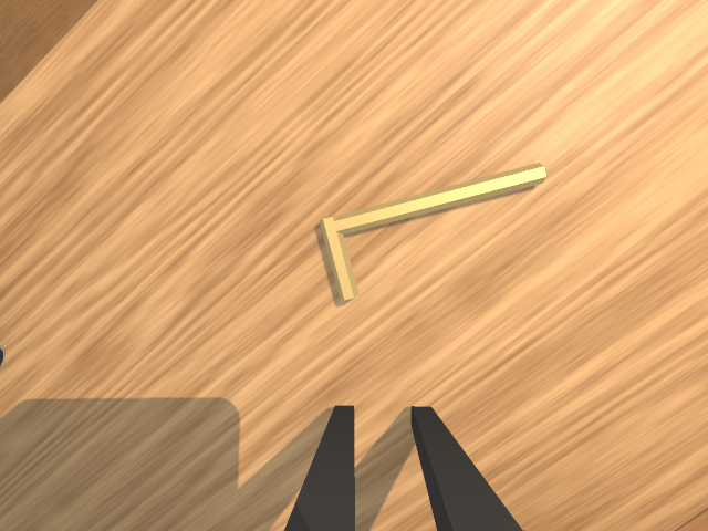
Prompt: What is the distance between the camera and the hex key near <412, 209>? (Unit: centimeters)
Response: approx. 10 cm

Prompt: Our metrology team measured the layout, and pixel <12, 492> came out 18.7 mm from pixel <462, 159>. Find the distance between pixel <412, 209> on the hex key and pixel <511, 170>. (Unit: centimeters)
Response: approx. 3 cm

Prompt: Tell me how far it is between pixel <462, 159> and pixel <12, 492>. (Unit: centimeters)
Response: It looks closer to 18.7 cm, so I'd double-check that 18.7 mm.

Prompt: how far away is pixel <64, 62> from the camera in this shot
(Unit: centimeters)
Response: approx. 10.4 cm

